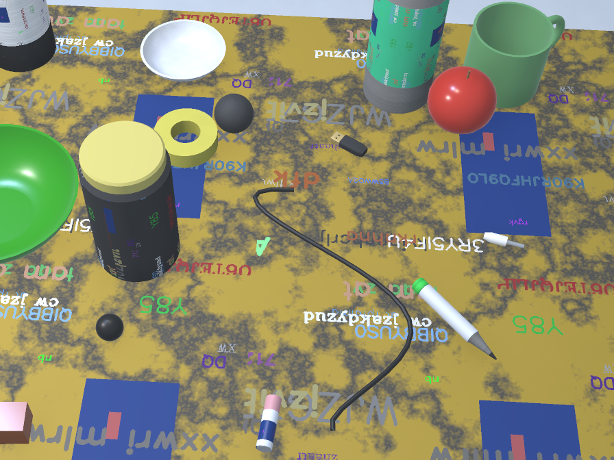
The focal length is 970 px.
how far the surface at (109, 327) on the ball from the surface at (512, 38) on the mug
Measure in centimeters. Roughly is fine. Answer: 57 cm.
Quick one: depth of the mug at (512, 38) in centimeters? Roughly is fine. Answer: 112 cm.
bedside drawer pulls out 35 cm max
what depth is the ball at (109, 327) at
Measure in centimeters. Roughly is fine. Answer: 88 cm.
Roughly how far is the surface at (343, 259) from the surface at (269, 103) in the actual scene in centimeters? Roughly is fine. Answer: 23 cm.
